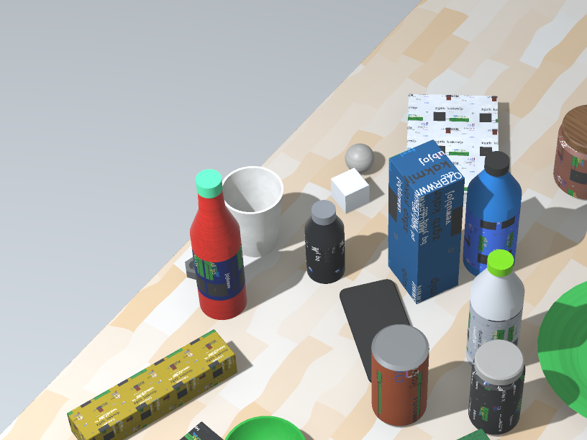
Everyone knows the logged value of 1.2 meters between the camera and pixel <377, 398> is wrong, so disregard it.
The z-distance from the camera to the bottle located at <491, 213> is 1.9 meters.
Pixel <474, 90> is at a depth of 2.2 meters.
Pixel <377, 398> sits 1.9 meters from the camera.
